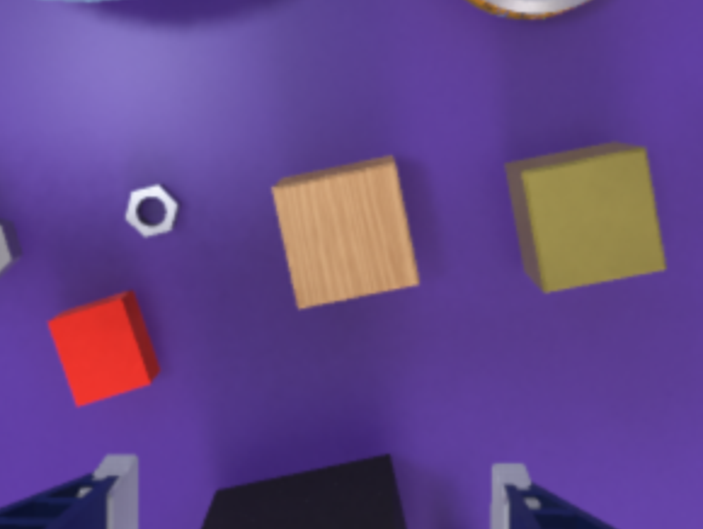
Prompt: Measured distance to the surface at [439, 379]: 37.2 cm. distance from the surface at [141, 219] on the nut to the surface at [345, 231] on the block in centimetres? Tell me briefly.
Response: I get 8.7 cm.

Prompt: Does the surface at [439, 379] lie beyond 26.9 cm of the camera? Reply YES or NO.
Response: YES.

